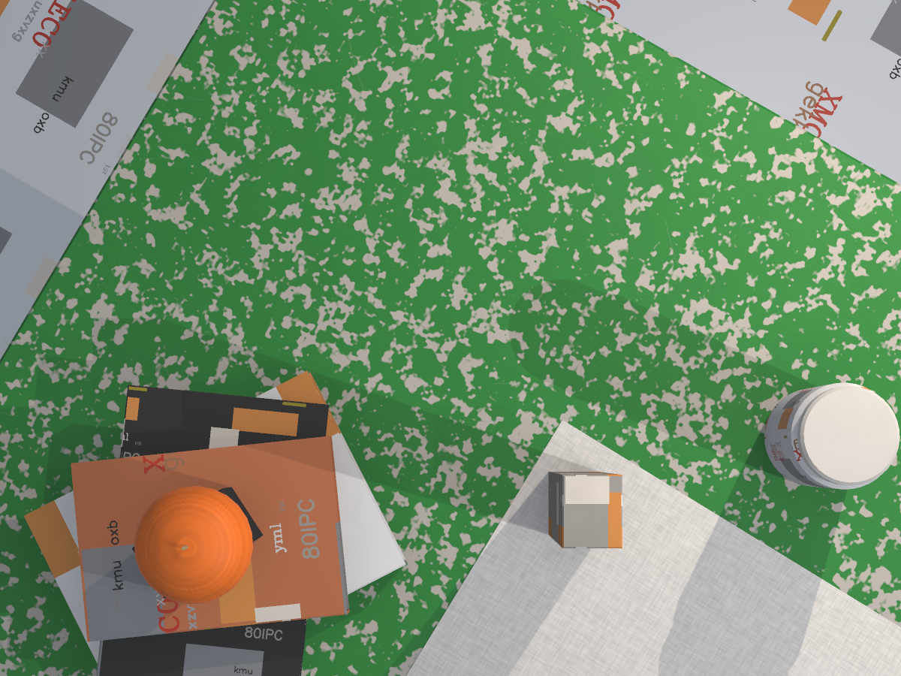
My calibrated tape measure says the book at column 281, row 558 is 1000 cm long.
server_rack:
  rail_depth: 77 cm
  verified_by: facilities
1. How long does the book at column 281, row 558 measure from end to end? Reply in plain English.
That 1000 cm doesn't fit this picture. I'd estimate 17.5 cm.
